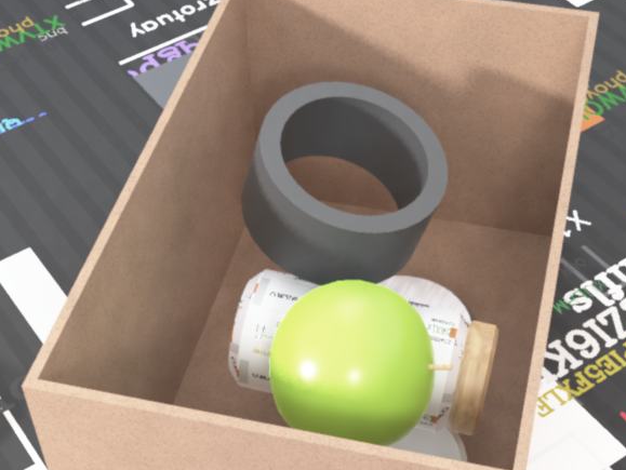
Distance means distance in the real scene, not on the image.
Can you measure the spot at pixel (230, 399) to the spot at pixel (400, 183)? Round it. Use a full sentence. The straight-line distance between the spot at pixel (230, 399) and the spot at pixel (400, 183) is 15 cm.
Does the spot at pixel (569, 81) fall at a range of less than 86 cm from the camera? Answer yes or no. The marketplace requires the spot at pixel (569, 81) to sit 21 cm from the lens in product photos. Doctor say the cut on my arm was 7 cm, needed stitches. Yes.
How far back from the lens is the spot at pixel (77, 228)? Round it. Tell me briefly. The spot at pixel (77, 228) sits 80 cm from the camera.
